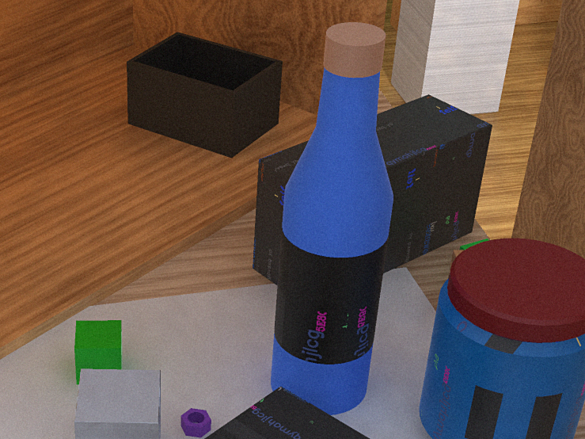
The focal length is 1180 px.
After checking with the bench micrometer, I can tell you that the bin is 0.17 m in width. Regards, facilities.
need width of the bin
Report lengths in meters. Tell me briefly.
0.17 m
